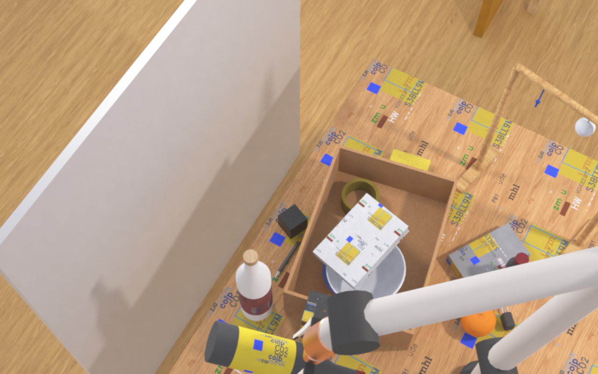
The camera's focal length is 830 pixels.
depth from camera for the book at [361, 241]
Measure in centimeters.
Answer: about 189cm
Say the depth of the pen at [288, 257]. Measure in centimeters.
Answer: about 199cm
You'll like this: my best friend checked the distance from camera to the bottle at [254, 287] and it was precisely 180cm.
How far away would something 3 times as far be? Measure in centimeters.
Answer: 540cm
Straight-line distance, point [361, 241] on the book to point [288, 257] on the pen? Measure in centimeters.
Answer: about 21cm
